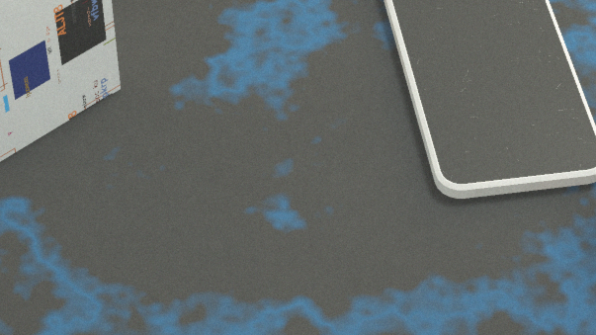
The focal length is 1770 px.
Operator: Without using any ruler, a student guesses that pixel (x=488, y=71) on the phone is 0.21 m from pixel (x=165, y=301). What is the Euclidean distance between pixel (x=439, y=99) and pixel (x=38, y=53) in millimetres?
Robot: 167 mm
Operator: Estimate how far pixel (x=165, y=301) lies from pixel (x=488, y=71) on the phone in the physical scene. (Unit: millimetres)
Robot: 176 mm
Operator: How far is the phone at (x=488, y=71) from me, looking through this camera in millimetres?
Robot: 748 mm
